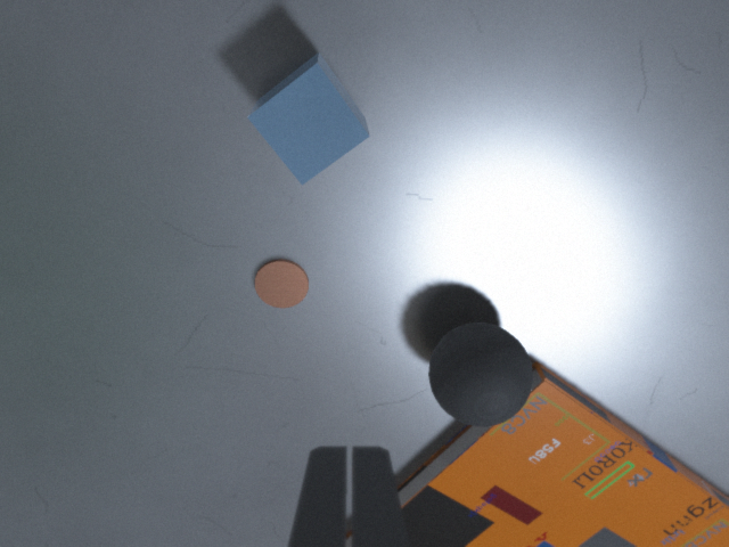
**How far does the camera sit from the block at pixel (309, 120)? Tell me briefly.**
Its depth is about 16.9cm.

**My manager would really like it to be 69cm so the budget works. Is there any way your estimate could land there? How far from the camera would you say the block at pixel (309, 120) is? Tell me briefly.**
About 16.9cm from the camera.

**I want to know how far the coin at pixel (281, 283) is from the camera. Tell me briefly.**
I'd estimate 22.1cm.

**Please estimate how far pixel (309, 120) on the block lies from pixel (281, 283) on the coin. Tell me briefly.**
The distance is about 7.3cm.

